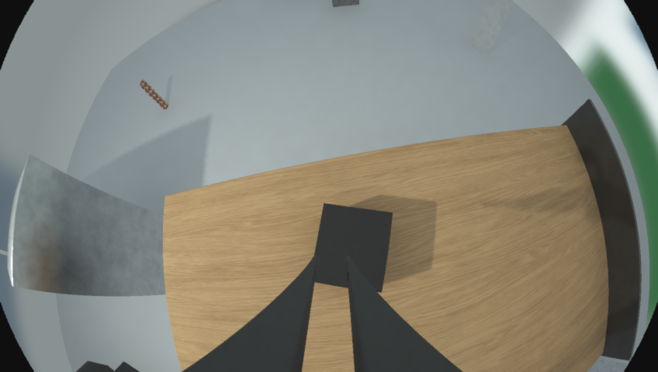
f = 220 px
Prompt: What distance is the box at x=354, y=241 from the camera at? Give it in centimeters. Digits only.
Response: 24.2

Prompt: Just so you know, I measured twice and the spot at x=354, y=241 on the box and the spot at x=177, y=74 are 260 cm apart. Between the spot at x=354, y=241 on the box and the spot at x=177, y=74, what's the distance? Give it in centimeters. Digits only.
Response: 260

